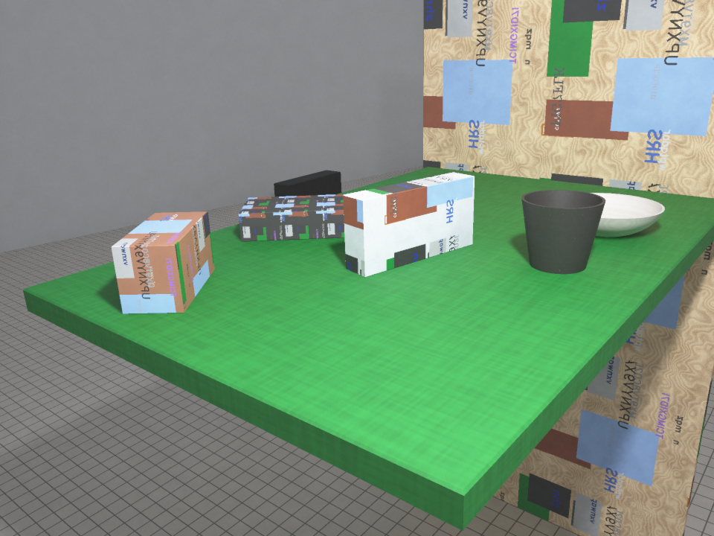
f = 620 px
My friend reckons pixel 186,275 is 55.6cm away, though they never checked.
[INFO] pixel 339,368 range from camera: 51.4cm
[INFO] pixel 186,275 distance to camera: 64.2cm
